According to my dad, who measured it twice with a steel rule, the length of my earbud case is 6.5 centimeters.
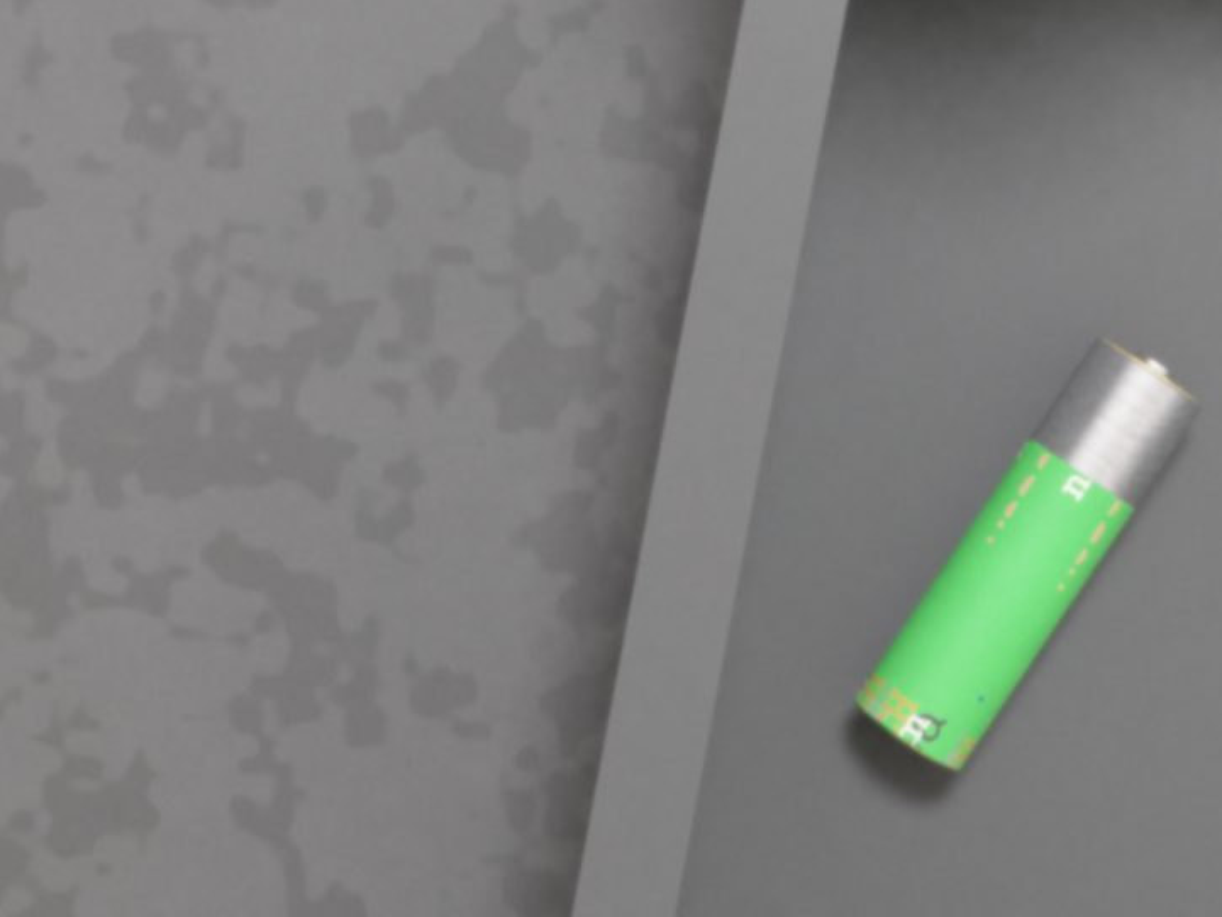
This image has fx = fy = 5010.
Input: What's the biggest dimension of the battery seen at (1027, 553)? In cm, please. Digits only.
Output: 5.1
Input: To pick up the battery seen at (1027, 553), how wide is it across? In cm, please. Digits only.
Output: 1.4
